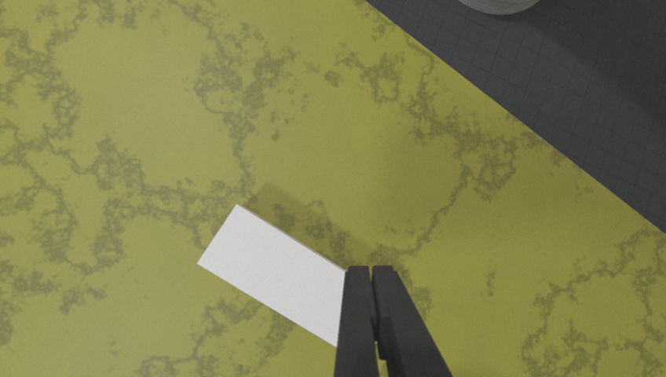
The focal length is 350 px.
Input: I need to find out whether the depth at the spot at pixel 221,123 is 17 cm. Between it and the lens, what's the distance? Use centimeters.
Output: 18.5
